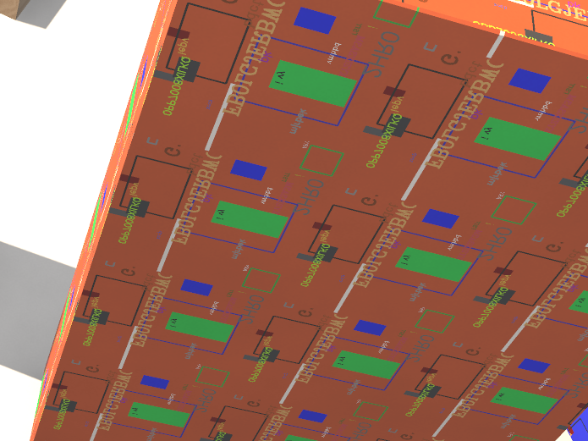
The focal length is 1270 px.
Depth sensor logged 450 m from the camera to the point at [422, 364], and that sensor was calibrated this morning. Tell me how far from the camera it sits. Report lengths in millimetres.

I think there's been a mix-up: it looks like 446mm, not 450 m.

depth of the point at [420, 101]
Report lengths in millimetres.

349mm

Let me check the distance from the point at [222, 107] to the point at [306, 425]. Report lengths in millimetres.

169mm

